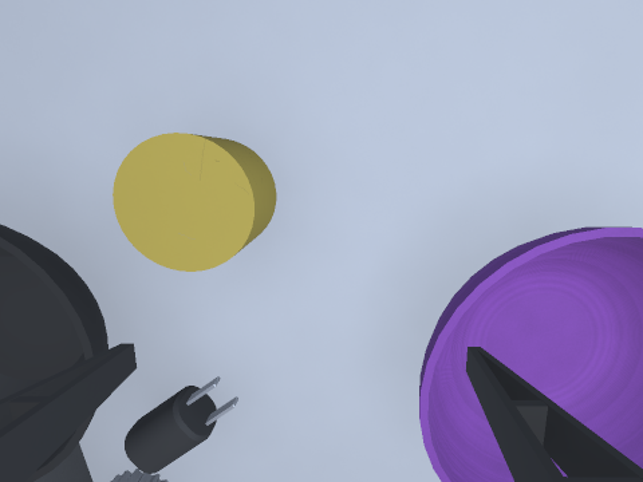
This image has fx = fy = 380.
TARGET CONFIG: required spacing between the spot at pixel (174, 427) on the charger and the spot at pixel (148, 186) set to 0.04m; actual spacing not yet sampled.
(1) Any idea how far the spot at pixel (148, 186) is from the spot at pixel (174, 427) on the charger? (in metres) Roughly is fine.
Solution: 0.1
